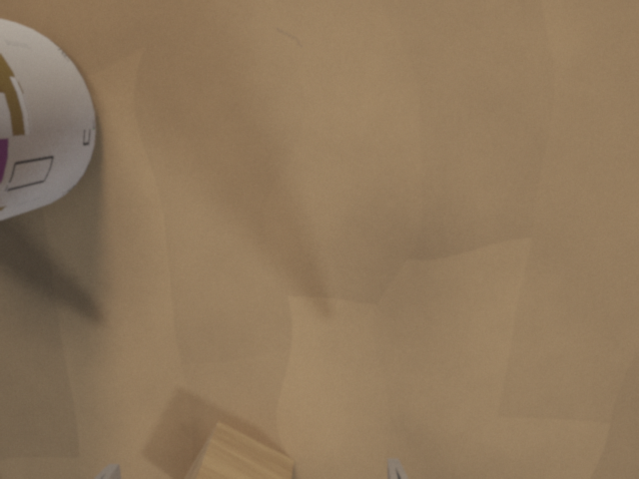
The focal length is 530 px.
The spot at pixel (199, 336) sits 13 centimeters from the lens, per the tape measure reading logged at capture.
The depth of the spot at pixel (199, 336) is 13 centimeters.
